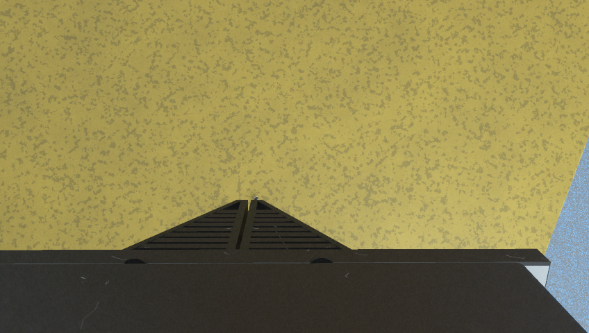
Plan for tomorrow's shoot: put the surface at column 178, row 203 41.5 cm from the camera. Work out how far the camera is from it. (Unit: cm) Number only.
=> 38.2
